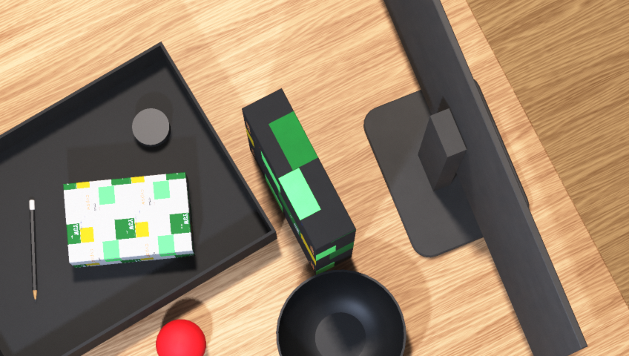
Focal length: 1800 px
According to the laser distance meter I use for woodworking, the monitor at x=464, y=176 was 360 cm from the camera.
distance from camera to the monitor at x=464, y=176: 360 cm
